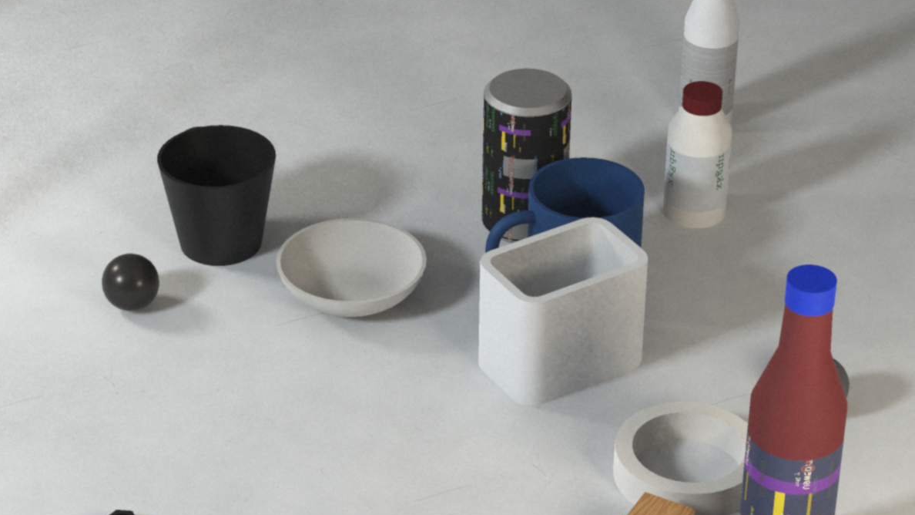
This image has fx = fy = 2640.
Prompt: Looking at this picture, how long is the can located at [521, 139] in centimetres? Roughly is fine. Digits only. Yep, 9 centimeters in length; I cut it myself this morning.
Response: 9

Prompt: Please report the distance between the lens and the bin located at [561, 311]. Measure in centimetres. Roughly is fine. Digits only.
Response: 154

